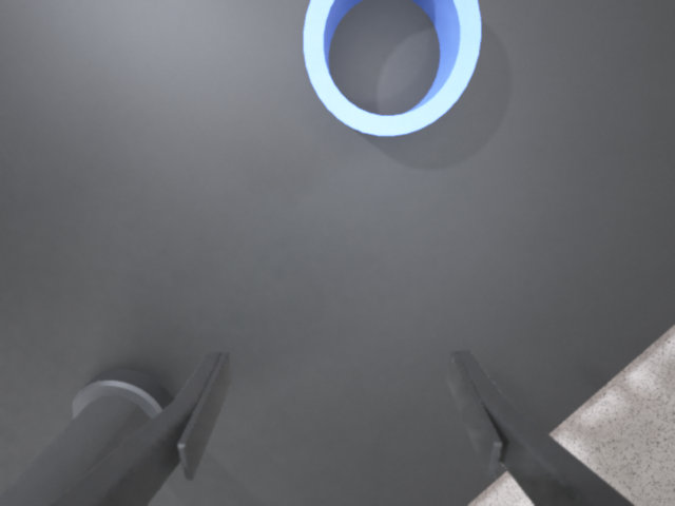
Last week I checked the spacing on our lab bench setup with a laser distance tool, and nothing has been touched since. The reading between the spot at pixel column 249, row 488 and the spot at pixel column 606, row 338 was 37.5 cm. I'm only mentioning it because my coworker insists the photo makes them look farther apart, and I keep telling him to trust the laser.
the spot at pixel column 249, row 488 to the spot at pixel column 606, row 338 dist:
37.5 cm
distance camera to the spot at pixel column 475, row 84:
24.8 cm
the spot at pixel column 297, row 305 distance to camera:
30.8 cm
